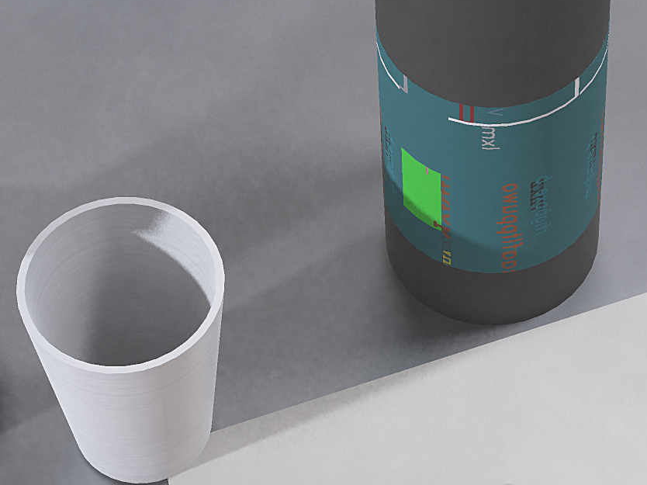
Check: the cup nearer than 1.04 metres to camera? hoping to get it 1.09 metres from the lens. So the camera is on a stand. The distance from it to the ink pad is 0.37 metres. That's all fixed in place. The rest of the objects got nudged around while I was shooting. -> no
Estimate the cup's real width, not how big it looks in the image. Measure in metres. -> 0.07
